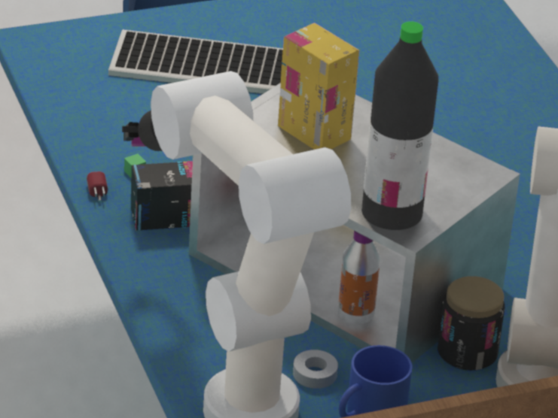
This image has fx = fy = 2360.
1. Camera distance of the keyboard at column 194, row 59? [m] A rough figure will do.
4 metres
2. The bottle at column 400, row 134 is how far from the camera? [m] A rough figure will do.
3.2 metres
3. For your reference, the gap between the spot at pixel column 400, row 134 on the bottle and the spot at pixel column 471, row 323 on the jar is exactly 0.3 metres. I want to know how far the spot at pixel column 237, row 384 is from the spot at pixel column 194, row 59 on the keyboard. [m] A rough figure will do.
0.9 metres
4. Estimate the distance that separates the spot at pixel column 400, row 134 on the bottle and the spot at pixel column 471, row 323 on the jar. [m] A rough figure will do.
0.3 metres
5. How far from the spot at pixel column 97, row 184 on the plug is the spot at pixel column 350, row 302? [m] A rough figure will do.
0.5 metres
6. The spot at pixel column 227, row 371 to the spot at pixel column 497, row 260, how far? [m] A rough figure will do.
0.5 metres
